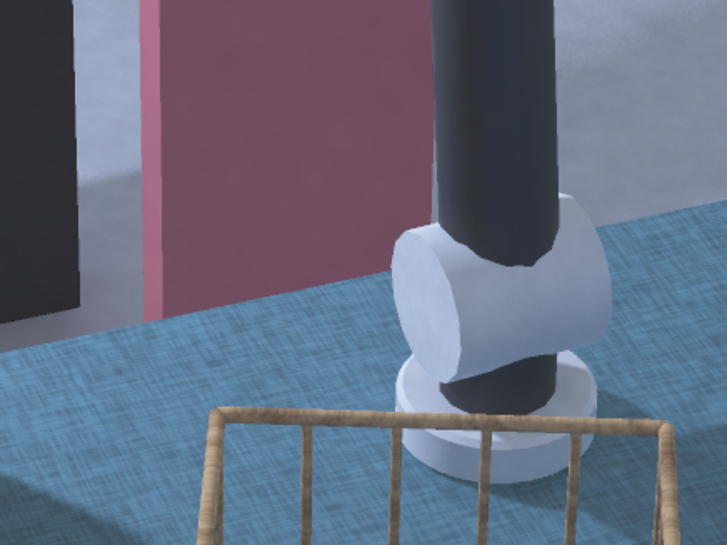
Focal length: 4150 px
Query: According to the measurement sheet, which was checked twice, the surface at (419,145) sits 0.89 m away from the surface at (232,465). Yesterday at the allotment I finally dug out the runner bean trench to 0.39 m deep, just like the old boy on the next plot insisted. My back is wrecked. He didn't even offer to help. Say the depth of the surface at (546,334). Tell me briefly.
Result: The camera depth at the surface at (546,334) is 2.06 m.
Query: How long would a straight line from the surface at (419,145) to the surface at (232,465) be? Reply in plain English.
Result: Straight-line distance, the surface at (419,145) to the surface at (232,465): 0.89 m.
